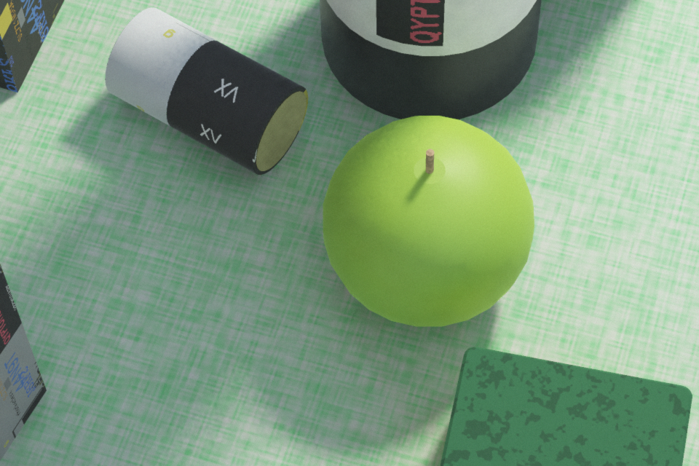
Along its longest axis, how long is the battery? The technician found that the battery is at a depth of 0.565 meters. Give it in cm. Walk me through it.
Depth ~ 56.5 cm (from the question)
Endpoints: (116, 40), (295, 138)
Apparent size = sqrt((295 - 116)**2 + (138 - 40)**2) = 204 px
Focal length ~ 1950 px
True size = depth * apparent size / focal length = 56.5 * 204 / 1950 = 5.9 cm
